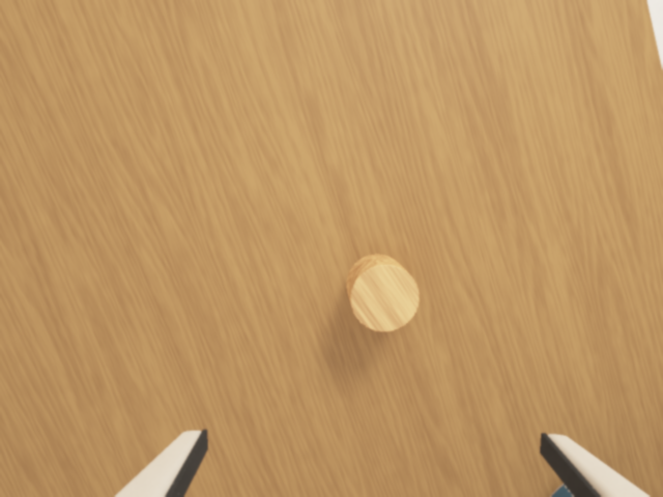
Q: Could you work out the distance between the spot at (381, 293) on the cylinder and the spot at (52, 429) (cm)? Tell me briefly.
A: About 23cm apart.
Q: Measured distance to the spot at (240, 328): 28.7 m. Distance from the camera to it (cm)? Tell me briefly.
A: It looks closer to 28.7cm, so I'd double-check that 28.7 m.
